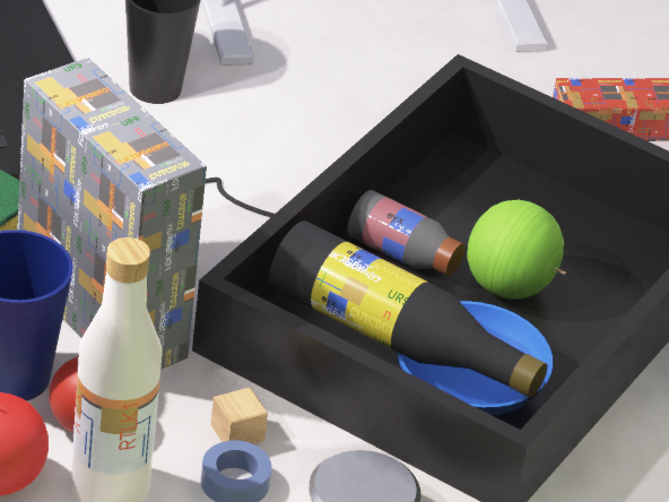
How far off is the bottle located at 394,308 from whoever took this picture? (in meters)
It's 2.18 meters away.

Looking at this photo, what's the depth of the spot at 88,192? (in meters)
Around 2.15 meters.

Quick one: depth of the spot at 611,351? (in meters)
Depth: 2.19 meters.

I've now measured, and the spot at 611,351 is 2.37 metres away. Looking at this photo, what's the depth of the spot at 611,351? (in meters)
The answer is 2.37 meters.

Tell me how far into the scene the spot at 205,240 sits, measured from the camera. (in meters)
2.55 meters.

